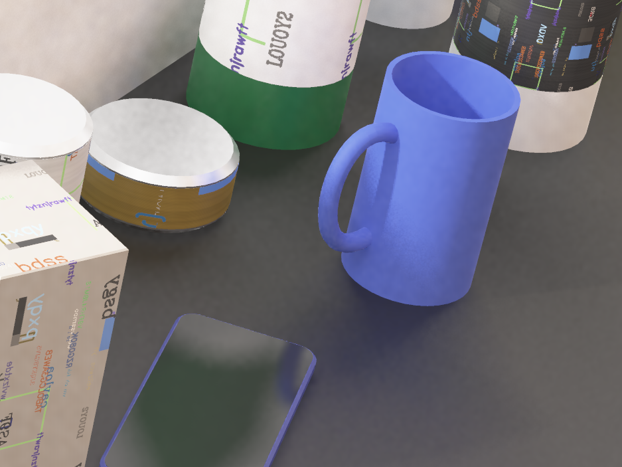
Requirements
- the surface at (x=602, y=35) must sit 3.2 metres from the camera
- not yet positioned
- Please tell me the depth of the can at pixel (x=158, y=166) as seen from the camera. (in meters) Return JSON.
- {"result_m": 1.68}
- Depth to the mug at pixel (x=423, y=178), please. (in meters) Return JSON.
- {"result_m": 1.64}
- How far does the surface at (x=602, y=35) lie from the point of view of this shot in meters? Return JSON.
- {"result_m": 1.82}
